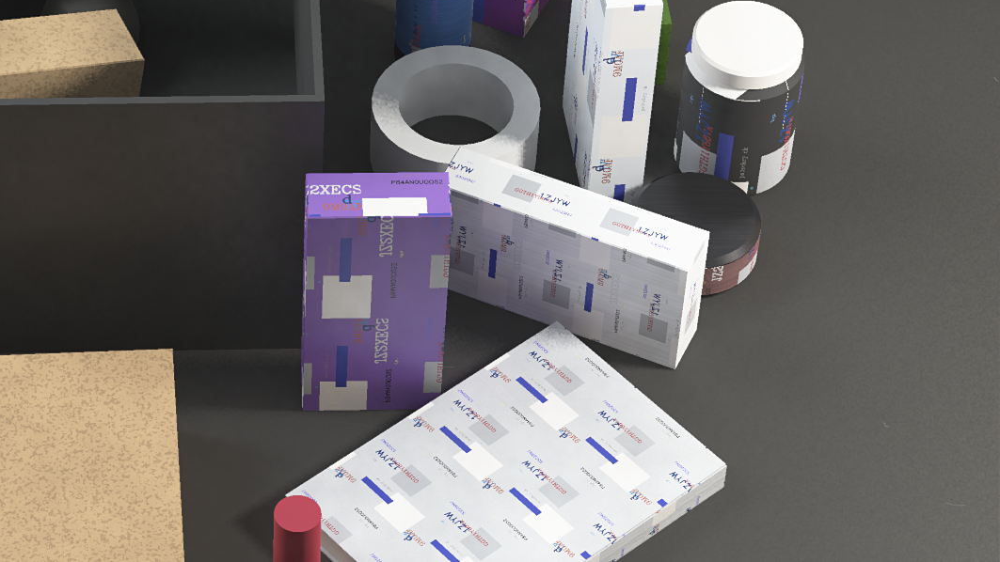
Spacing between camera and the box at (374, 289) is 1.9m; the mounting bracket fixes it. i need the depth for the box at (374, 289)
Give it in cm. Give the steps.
Distance from the camera ≈ 190.0 cm (given)
So the depth is 190.0 cm.
